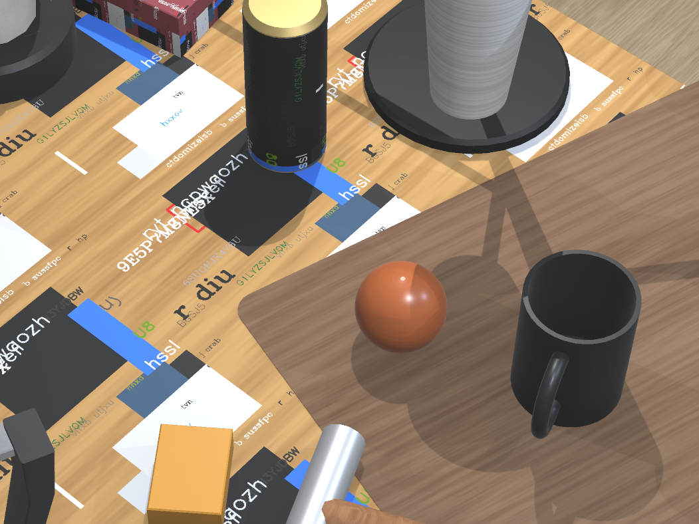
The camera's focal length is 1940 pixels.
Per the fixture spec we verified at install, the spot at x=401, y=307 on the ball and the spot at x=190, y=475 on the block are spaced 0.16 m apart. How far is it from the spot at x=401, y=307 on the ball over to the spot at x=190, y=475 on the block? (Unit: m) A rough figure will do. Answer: 0.16
